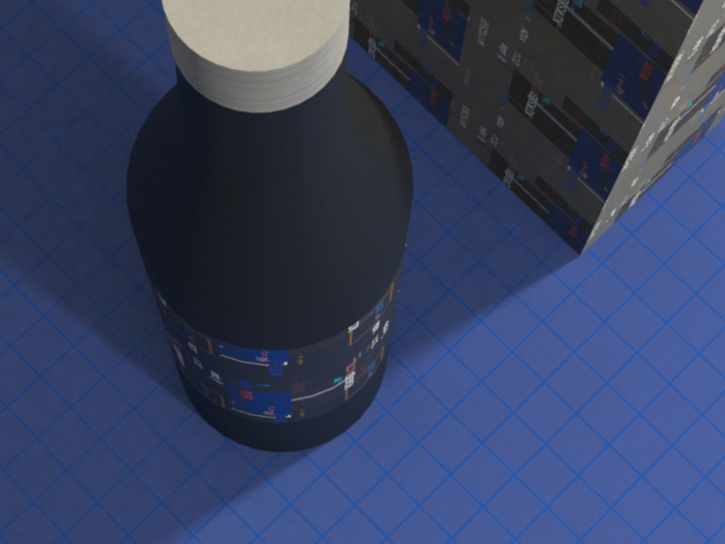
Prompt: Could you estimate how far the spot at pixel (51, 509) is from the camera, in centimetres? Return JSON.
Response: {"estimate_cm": 48.3}

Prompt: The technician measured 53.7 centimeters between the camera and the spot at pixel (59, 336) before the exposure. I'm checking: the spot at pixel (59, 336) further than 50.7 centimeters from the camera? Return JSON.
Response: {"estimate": true}

